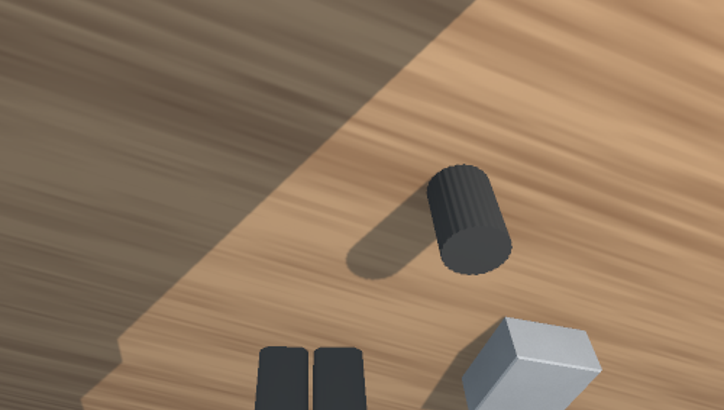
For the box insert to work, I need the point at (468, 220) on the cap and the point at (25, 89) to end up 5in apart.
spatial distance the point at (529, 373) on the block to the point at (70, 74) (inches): 8
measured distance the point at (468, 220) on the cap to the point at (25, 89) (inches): 6
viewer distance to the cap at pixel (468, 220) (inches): 7
